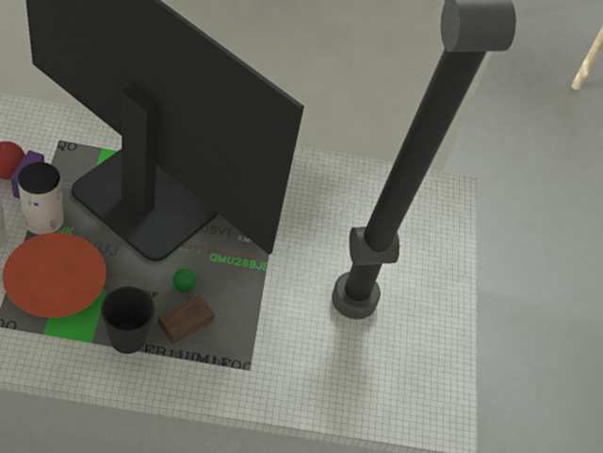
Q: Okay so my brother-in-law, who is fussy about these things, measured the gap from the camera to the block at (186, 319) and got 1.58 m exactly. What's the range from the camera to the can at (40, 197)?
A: 1.57 m
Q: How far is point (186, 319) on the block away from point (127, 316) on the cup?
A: 0.09 m
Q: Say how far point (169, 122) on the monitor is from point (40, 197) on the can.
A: 0.25 m
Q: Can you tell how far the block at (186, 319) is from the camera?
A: 1.58 m
